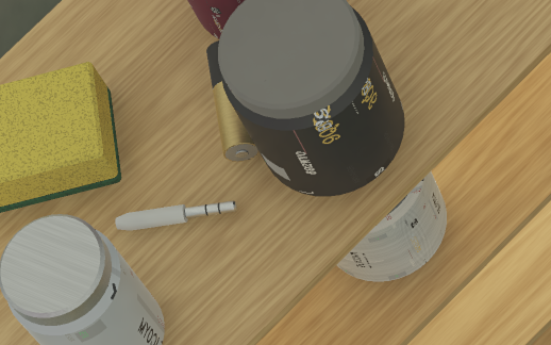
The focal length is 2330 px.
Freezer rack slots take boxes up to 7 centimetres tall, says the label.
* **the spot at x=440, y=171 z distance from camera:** 146 centimetres
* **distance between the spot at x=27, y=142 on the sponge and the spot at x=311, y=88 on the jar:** 20 centimetres
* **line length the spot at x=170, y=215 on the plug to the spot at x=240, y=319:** 8 centimetres
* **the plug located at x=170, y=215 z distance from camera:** 131 centimetres
